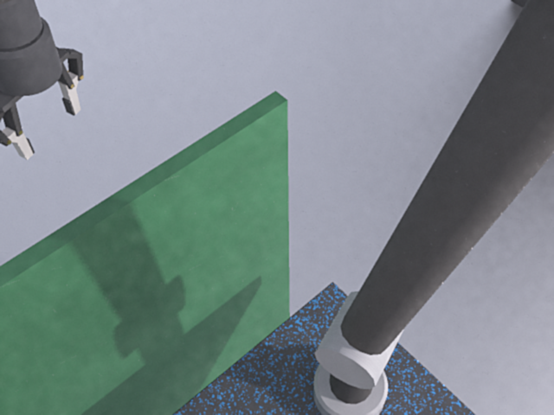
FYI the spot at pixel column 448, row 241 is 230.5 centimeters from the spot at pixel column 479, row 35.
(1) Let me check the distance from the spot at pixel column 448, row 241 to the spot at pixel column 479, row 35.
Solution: The stated value is 230.5 centimeters.
